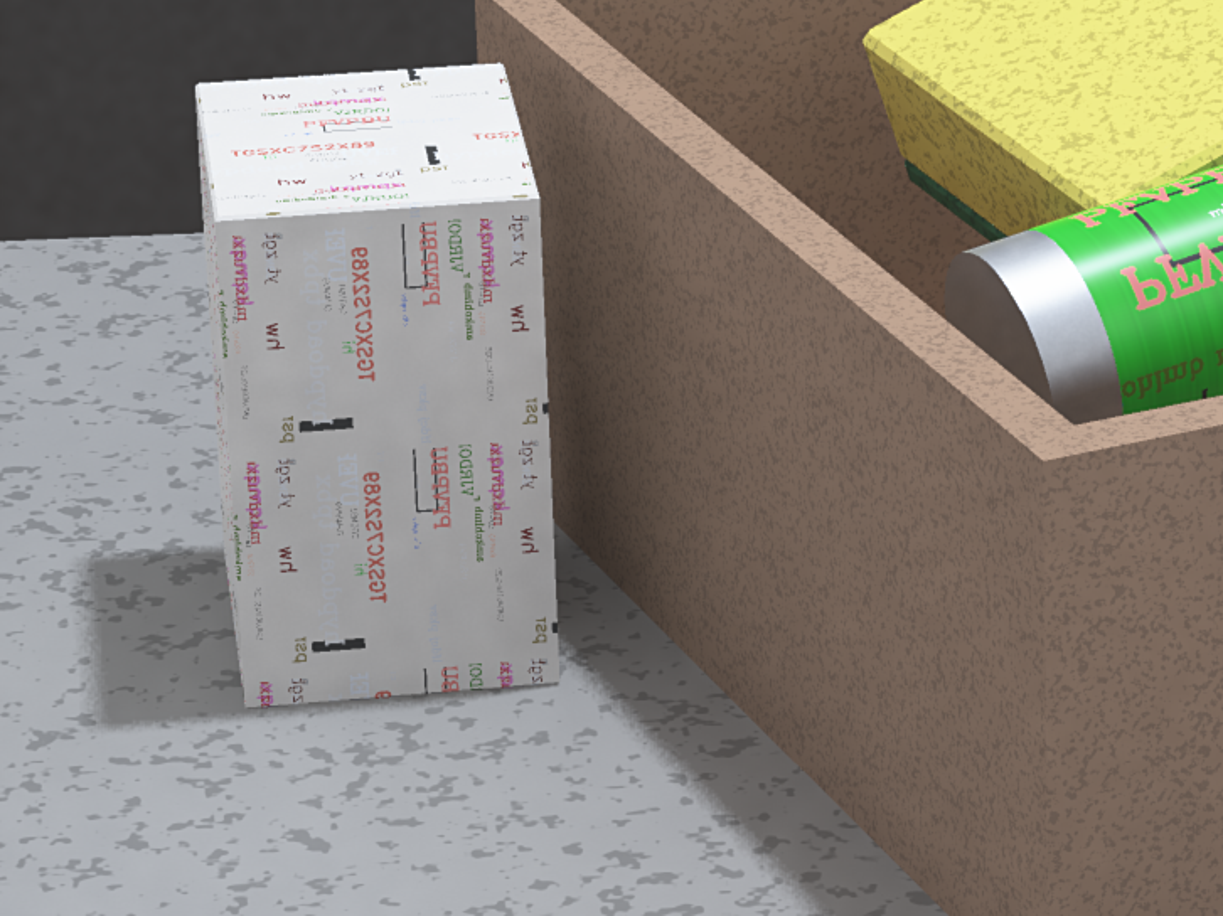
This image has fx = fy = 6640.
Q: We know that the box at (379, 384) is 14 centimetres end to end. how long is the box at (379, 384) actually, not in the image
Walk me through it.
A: Actual span: about 14.0 cm (as stated)
No estimate is needed, so the answer is 14.0 cm.
